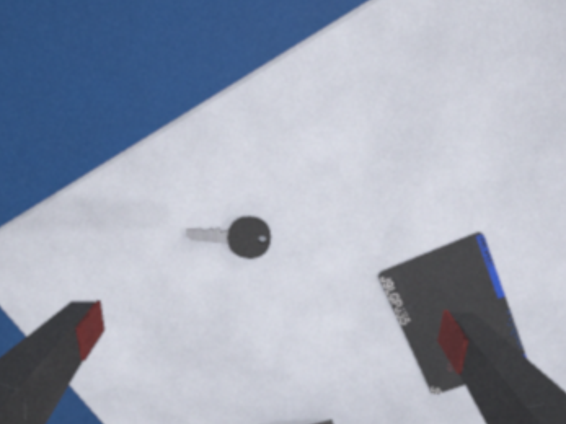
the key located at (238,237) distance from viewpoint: 0.204m.
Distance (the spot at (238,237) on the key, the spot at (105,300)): 0.084m.
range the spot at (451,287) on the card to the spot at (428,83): 0.101m.
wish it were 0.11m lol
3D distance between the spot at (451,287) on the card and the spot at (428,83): 0.101m.
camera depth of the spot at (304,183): 0.199m.
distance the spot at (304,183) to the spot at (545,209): 0.114m.
